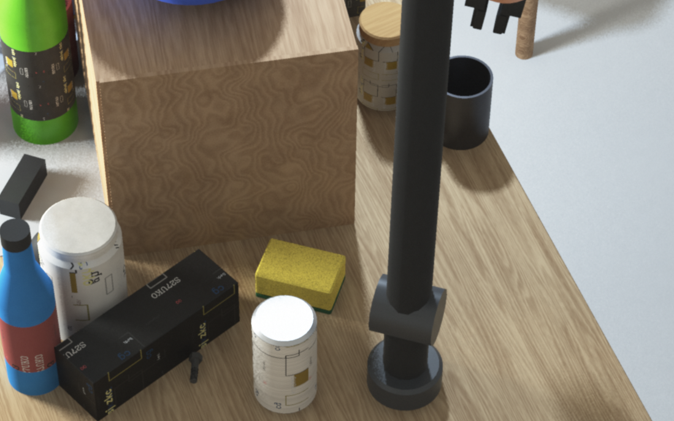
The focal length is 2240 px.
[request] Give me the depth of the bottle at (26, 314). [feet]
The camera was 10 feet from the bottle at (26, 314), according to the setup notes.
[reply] 10
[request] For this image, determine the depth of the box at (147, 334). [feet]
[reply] 10.3
